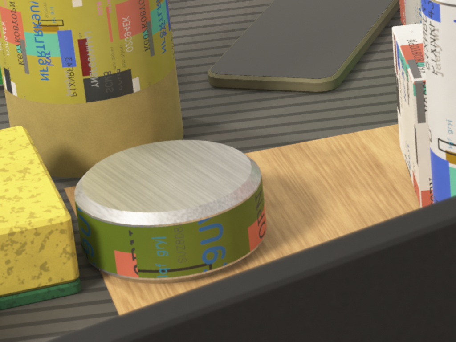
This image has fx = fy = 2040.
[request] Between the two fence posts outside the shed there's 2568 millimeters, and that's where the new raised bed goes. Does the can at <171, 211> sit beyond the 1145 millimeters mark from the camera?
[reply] No
